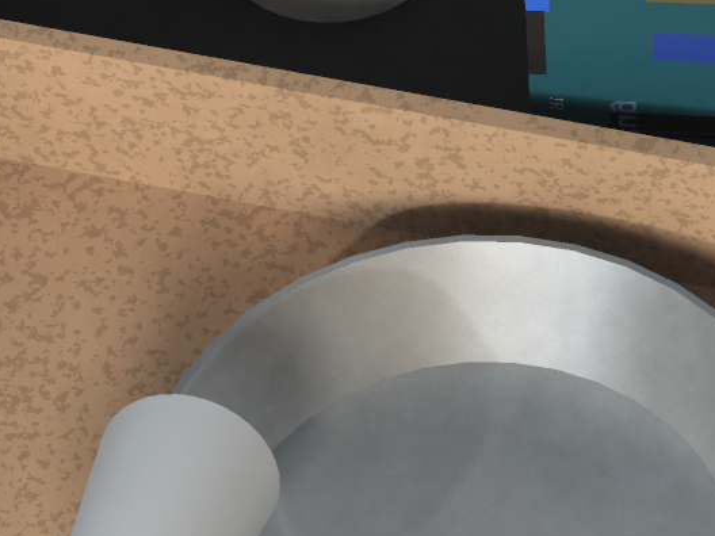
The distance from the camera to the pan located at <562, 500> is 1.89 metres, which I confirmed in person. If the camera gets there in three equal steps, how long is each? 0.63 metres
